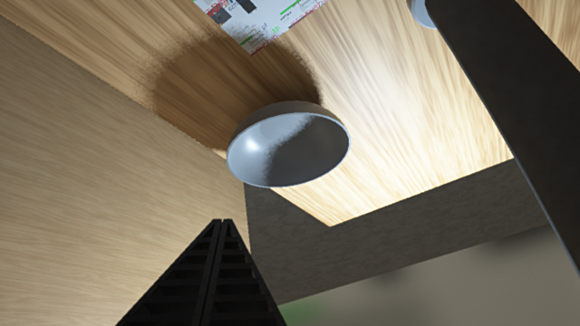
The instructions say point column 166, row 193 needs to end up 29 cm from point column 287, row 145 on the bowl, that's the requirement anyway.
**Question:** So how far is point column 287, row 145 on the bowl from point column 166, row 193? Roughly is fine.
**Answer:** 38 cm

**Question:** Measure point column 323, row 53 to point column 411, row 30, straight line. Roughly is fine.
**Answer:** 11 cm

